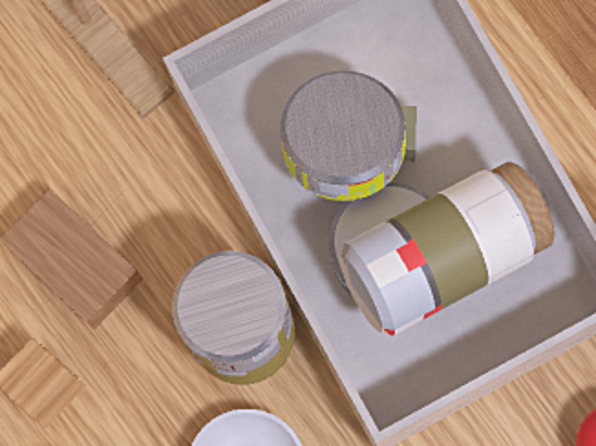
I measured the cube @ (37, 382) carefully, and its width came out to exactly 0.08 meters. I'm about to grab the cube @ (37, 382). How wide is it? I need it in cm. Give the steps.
Actual size = 8.0 cm, as given
There's nothing to calculate: the width is 8.0 cm.
